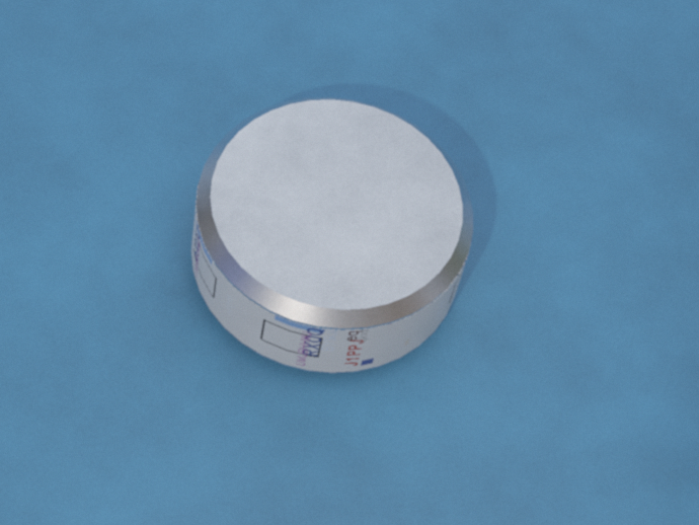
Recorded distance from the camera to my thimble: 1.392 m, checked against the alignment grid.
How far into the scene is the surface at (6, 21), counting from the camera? 0.64 m
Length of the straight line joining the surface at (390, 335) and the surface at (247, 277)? 0.047 m
